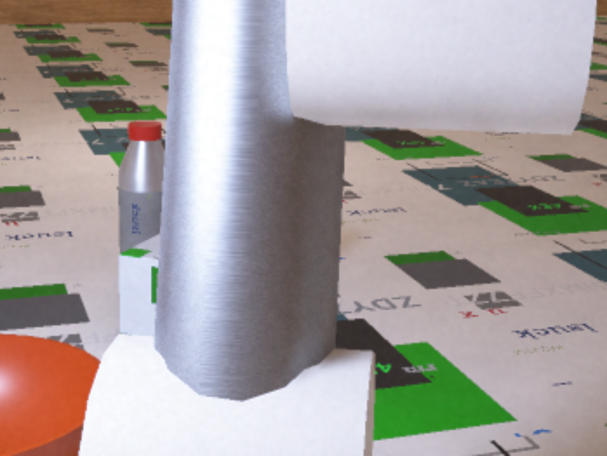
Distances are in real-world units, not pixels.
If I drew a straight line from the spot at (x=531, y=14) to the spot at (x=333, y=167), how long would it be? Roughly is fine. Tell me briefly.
0.11 metres or so.

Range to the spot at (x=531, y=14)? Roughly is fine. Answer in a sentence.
That's 0.38 metres.

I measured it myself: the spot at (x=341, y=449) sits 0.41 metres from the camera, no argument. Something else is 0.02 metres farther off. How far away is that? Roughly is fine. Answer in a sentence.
Going by the figure you gave, it's 0.43 metres.

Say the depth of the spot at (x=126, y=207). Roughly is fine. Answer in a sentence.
The depth is 0.94 metres.

